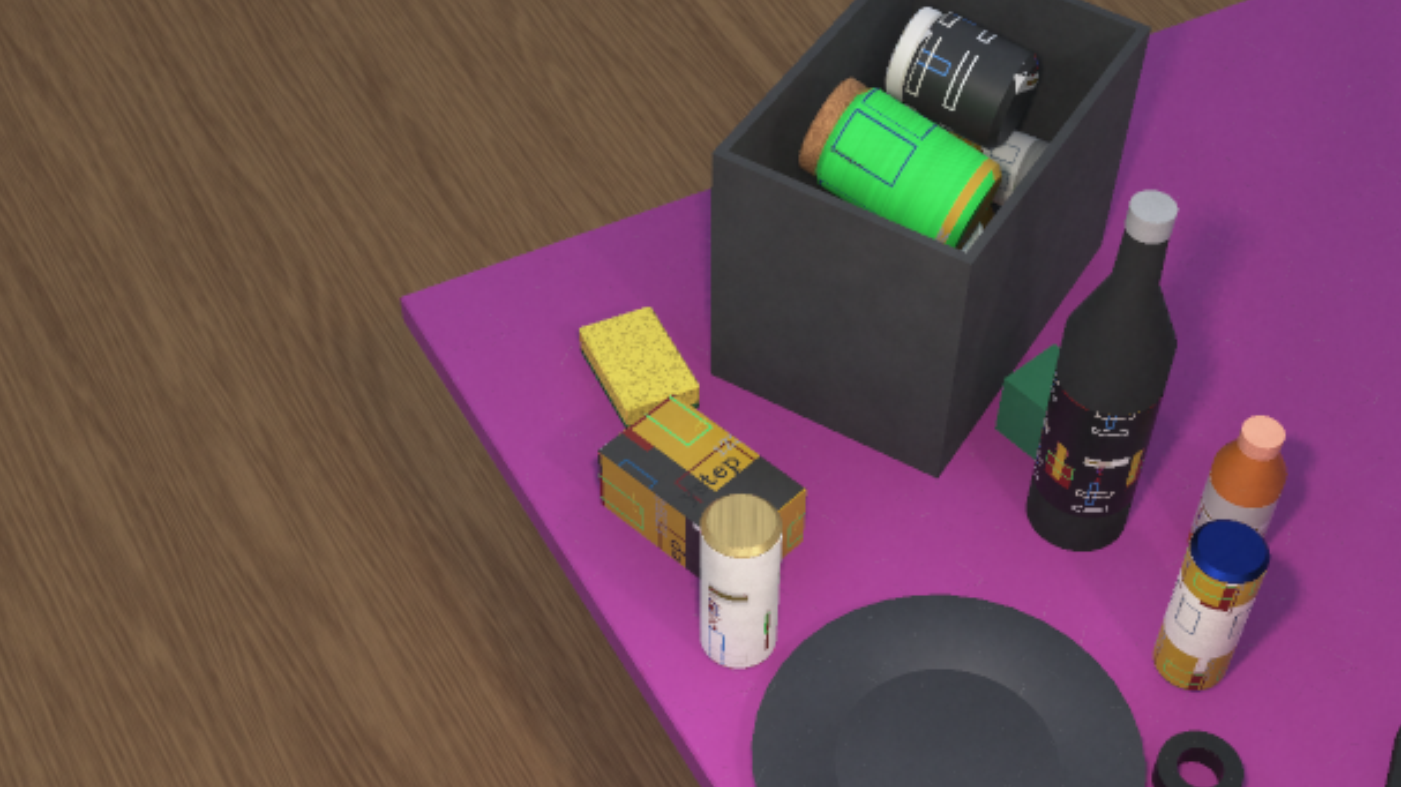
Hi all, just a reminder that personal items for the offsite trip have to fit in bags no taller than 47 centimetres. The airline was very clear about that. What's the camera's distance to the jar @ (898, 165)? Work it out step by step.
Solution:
Physical size: about 13.4 cm
Edges: (815, 117), (981, 216)
Apparent size = sqrt((981 - 815)^2 + (216 - 117)^2) = 193 px
Focal length: about 1890 px
Depth = focal length * physical size / apparent size = 1890 * 13.4 / 193 = 131.2 cm
